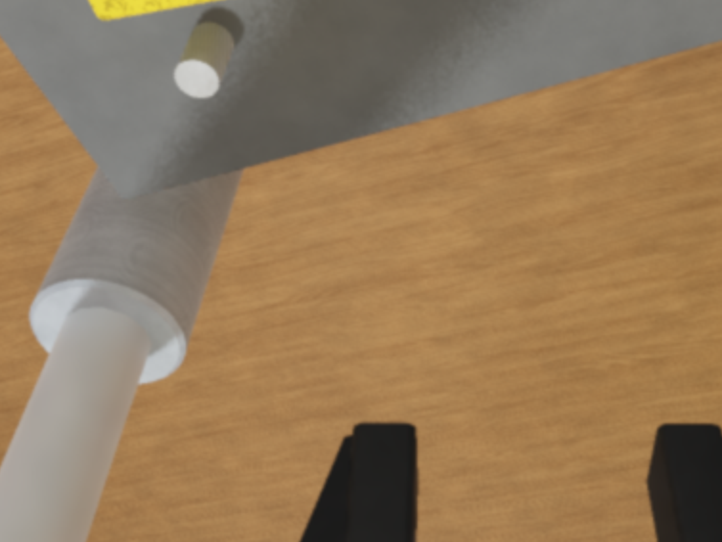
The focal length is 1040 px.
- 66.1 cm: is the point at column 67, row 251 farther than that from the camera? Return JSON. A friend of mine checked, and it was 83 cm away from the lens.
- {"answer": true}
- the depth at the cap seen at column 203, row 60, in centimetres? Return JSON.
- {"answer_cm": 62.1}
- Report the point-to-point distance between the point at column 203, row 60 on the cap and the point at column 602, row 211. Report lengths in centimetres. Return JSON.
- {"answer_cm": 140.3}
